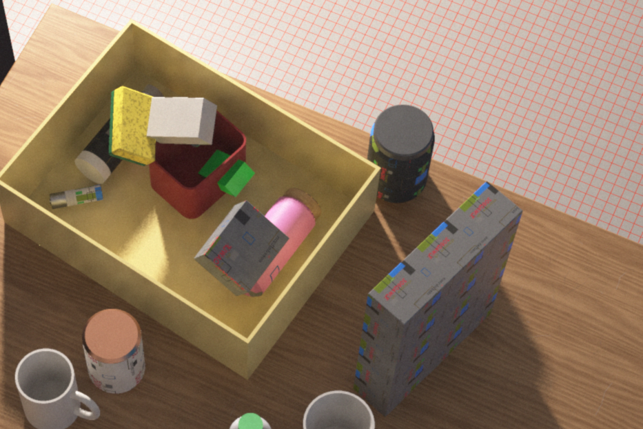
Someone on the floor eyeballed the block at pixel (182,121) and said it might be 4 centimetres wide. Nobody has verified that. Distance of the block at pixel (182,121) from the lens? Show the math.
Physical span ≈ 5.9 cm
Endpoints: (181, 143), (182, 98)
Span in the image = √((182 - 181)² + (143 - 98)²) = 45 px
Focal length ≈ 1800 px
Depth = focal length · physical span / span in the image = 1800 · 5.9 / 45 = 236.0 cm
